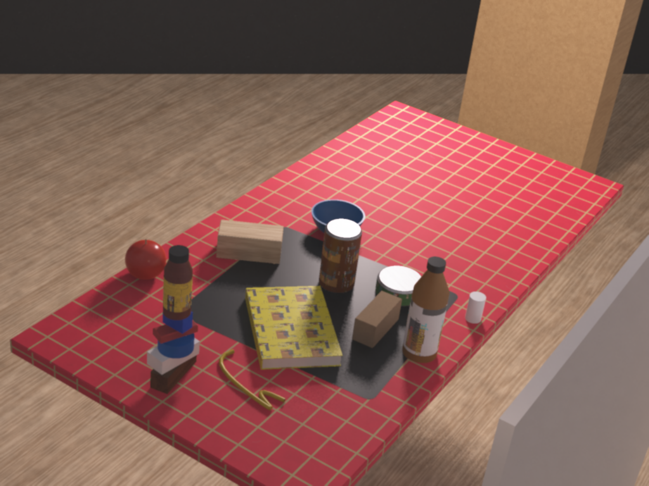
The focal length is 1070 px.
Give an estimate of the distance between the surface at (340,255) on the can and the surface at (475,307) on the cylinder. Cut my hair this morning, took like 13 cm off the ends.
25 cm.
